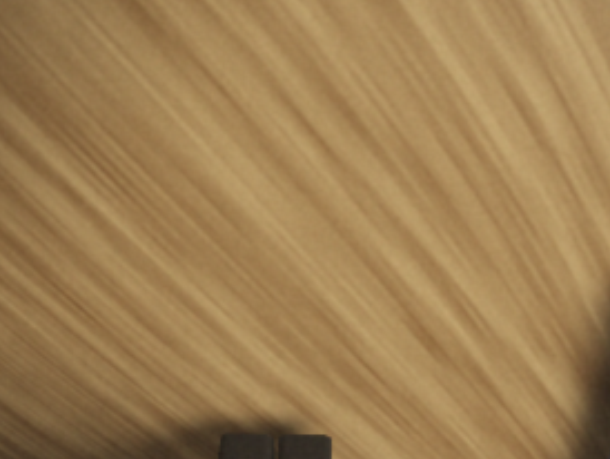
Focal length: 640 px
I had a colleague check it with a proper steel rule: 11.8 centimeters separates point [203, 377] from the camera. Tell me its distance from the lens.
11.8 centimeters, going by the figure you gave.
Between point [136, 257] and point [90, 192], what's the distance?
It comes to 1.4 centimeters.
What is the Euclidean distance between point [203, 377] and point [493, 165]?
6.5 centimeters
